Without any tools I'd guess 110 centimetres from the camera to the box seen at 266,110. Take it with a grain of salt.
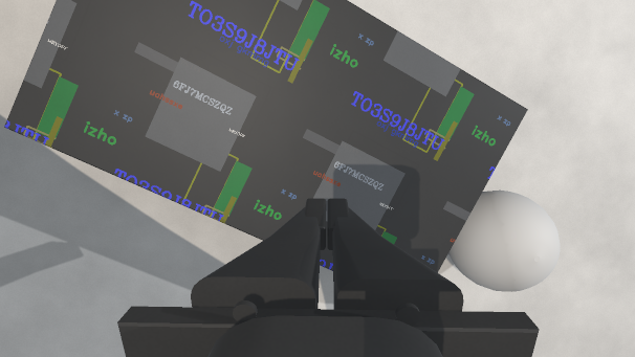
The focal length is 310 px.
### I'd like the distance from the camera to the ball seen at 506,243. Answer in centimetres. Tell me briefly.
Depth: 17.9 cm.

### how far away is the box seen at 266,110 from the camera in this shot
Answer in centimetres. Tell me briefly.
16.6 cm.

